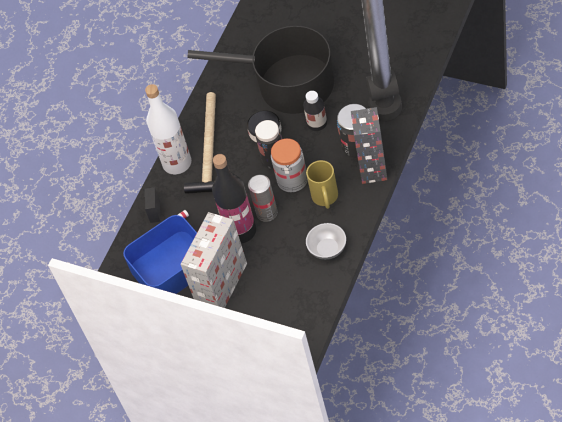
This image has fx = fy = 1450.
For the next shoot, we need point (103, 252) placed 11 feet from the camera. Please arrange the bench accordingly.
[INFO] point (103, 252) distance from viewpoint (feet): 14.4
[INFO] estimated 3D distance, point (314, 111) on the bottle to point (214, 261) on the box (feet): 1.8
